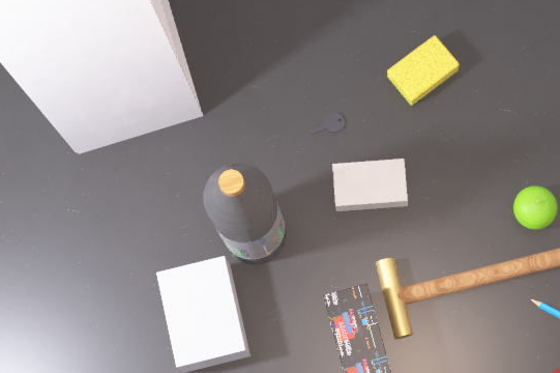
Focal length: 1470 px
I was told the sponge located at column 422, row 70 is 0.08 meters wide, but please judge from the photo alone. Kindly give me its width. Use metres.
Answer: 0.06
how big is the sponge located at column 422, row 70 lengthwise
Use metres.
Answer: 0.09
